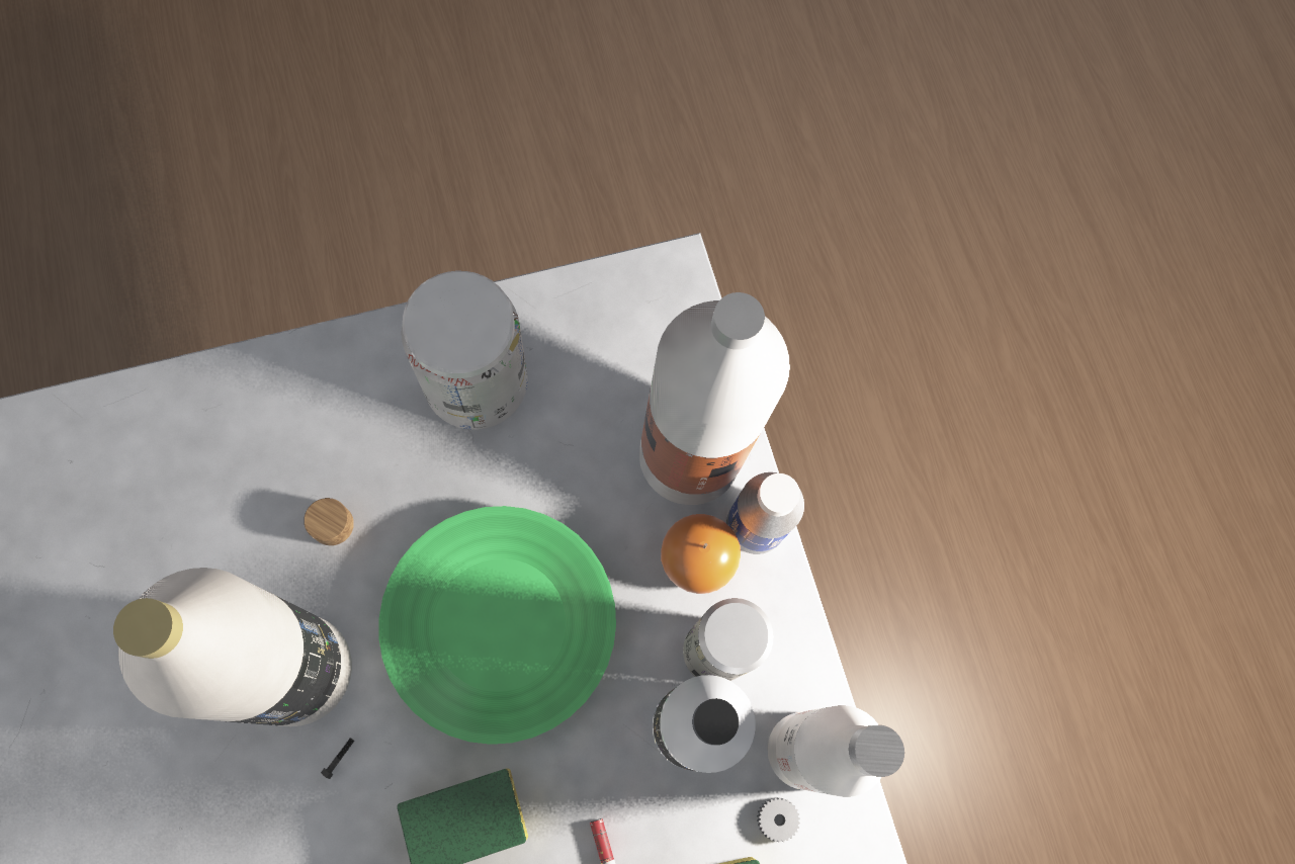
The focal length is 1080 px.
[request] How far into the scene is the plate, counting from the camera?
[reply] The camera is 875 mm from the plate.
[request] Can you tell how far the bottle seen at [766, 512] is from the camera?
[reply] Depth: 809 mm.
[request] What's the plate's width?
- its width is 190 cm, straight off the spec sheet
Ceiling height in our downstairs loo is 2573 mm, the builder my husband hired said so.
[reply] Roughly 188 mm. The 190 cm figure must have the wrong number or unit.
